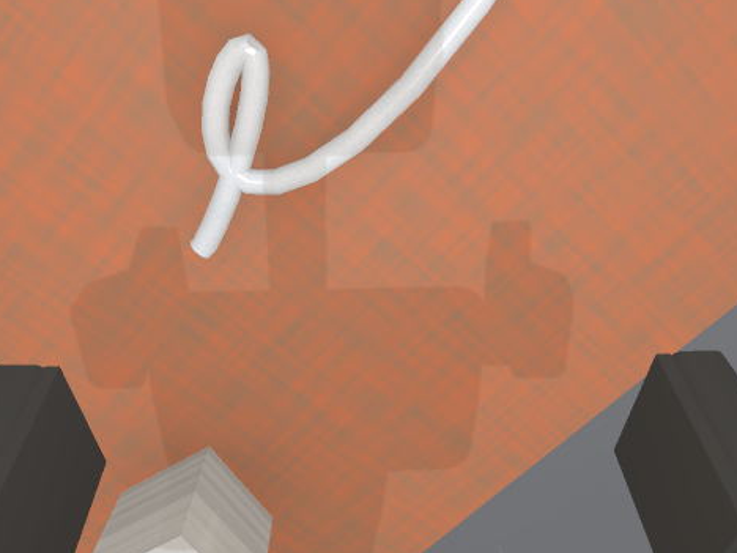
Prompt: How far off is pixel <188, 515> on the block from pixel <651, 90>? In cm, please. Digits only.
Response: 17.1

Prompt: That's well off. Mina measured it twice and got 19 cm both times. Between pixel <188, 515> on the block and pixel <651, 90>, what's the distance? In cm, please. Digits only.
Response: 19

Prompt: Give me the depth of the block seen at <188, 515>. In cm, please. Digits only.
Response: 19.2

